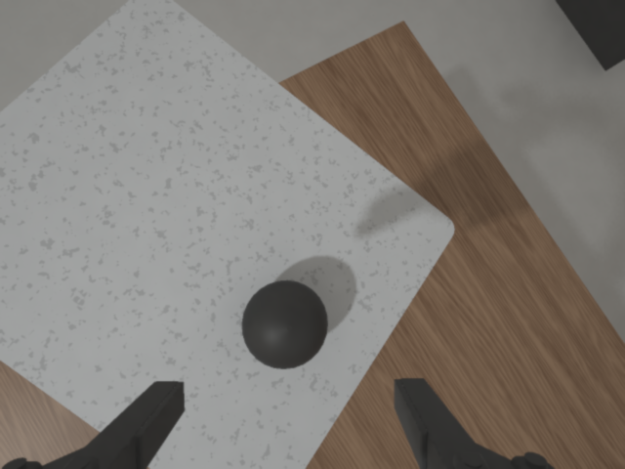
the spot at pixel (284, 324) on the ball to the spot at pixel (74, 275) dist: 7.3in
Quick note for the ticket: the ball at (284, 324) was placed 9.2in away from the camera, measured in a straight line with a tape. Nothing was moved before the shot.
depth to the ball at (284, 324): 9.2in
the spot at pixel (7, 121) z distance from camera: 11.3in
